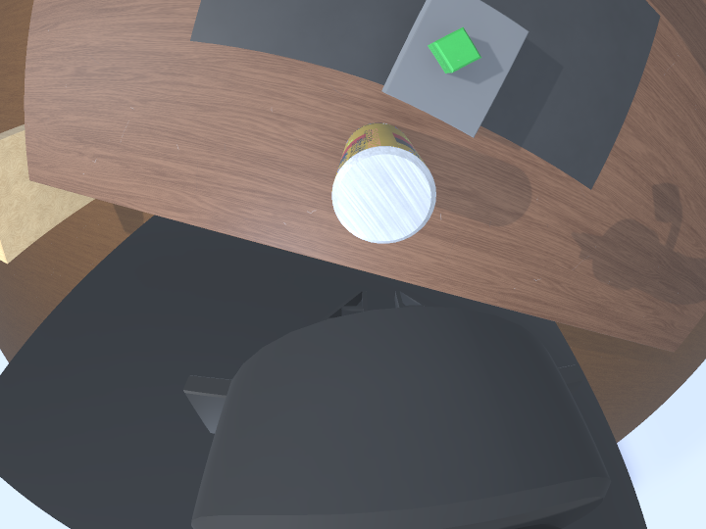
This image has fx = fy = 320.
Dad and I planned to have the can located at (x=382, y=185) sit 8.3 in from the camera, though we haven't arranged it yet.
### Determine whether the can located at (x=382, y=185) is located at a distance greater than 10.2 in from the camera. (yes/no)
No.

